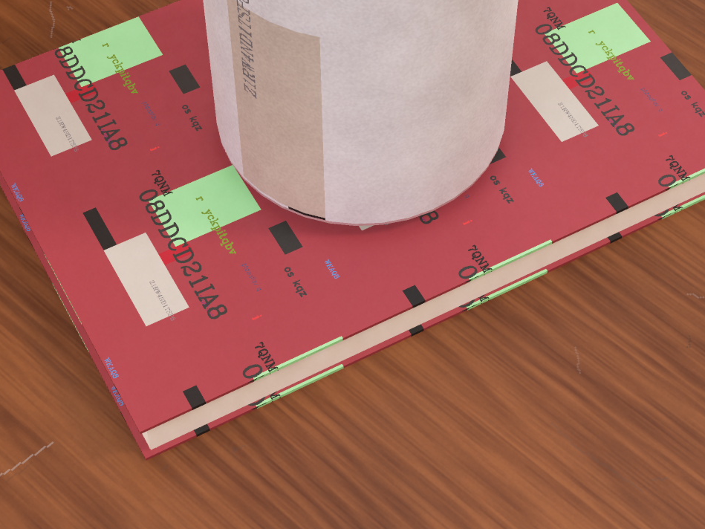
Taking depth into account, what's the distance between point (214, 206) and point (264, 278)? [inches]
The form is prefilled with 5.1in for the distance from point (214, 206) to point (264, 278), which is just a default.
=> Somewhere around 1in.
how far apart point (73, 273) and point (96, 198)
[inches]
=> The distance is about 0.9in.
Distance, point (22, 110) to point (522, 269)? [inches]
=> About 5.3in, straight-line.
